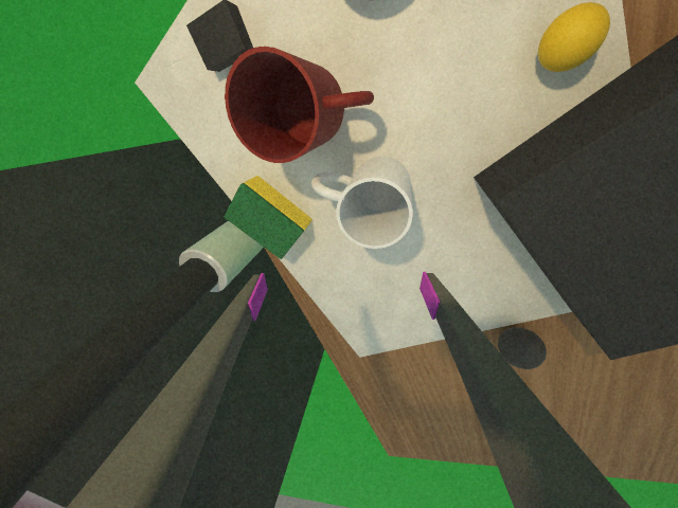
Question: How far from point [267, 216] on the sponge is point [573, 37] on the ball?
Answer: 30.7 centimetres

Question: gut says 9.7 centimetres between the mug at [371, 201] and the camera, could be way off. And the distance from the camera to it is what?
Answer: 30.5 centimetres

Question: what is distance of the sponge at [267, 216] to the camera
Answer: 30.7 centimetres

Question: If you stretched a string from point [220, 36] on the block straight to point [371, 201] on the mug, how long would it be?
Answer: 22.2 centimetres

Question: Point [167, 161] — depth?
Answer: 62 centimetres

